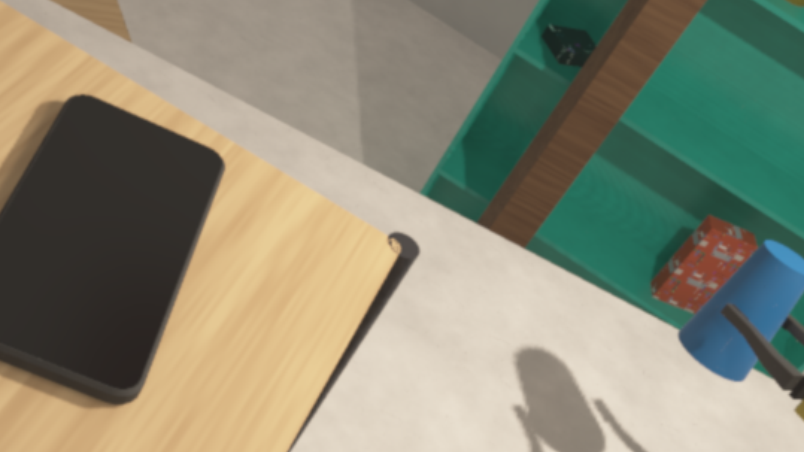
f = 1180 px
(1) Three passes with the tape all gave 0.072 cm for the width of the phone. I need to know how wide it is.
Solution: Roughly 0.072 meters. The 0.072 cm figure must have the wrong number or unit.
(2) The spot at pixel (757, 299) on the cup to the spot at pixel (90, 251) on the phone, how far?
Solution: 0.656 meters
